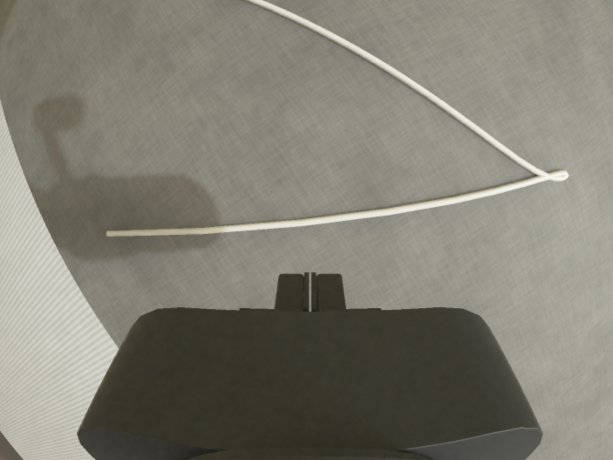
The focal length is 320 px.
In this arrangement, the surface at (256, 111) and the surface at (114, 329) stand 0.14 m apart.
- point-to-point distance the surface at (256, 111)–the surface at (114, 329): 0.14 m
